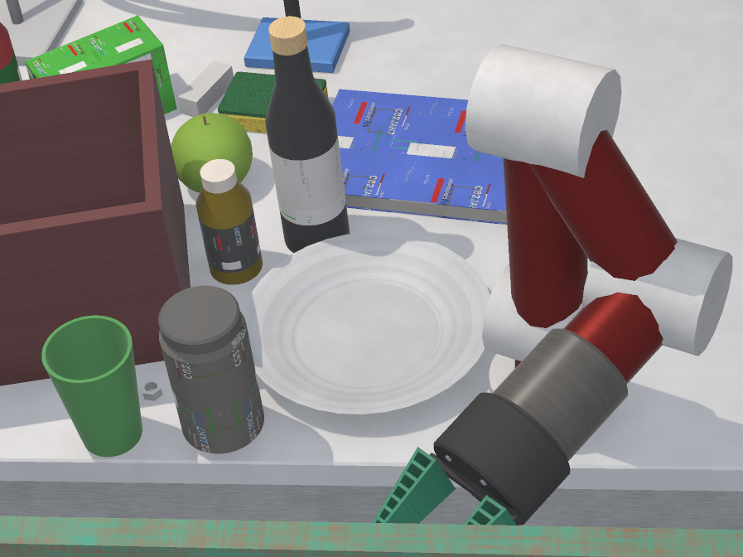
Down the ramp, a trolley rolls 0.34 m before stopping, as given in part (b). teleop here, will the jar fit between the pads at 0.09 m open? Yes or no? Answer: yes
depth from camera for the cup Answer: 1.27 m
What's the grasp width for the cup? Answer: 0.06 m
